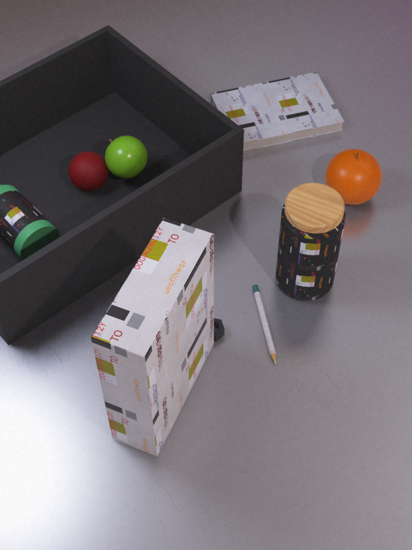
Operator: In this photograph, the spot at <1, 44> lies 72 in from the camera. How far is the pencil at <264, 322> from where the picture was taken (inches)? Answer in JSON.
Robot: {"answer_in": 54.5}
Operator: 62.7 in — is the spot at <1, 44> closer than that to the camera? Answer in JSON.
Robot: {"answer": false}
